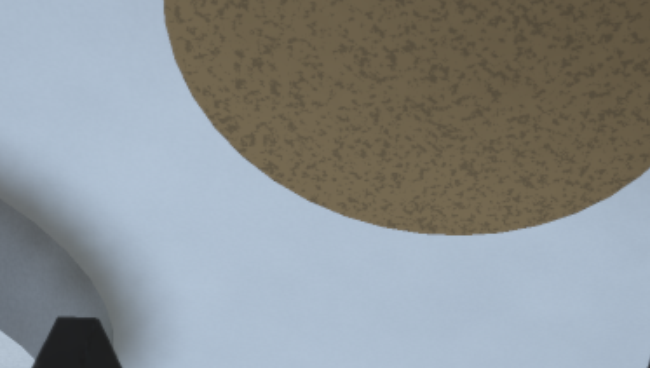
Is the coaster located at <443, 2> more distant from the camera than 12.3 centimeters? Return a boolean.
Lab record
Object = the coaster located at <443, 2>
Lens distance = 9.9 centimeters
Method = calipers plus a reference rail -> False
